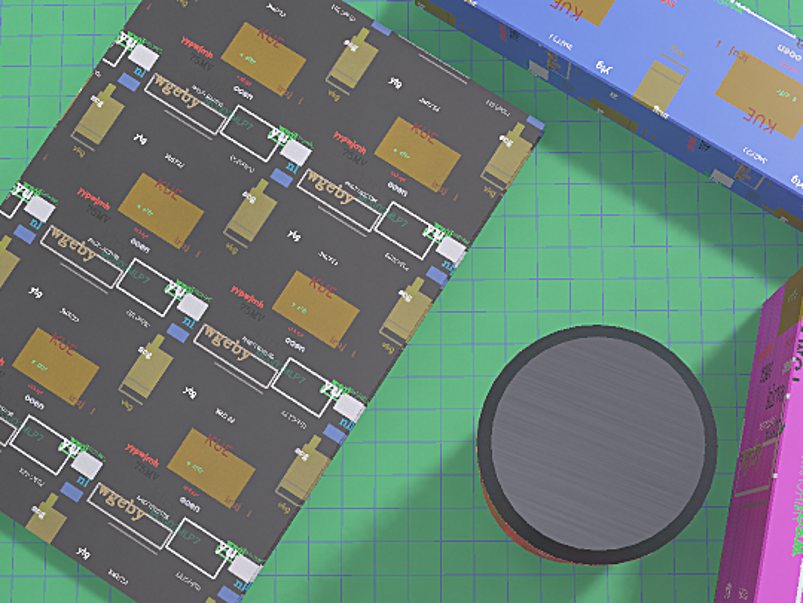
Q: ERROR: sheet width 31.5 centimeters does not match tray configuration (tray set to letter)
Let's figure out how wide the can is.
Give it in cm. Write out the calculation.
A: Distance from the camera ~ 40.7 cm
Edge pixels: (476, 445), (717, 445)
Size in the image = 717 - 476 = 241 px
Focal length ~ 1490 px
Actual size = distance from the camera * size in the image / focal length = 40.7 * 241 / 1490 = 6.6 cm
